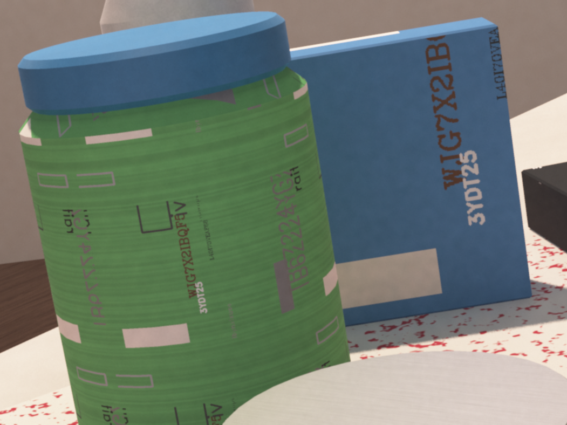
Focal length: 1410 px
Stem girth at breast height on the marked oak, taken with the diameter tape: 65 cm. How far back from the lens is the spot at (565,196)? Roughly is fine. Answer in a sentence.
The camera is 51 cm from the spot at (565,196).

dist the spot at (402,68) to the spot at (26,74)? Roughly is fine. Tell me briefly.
Around 14 cm.

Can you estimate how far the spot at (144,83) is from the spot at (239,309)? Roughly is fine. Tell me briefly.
Roughly 6 cm.

